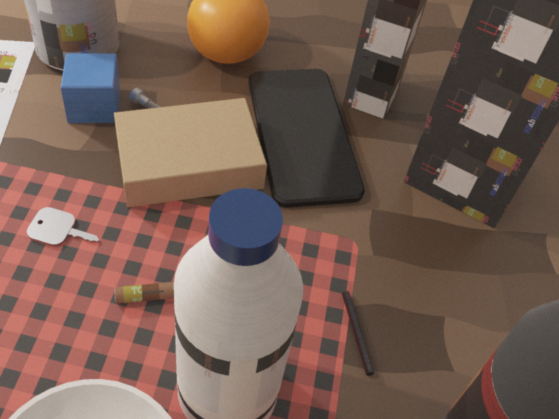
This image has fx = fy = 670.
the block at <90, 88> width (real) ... 1.8 inches
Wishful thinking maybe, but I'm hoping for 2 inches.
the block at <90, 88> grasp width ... 1.8 inches
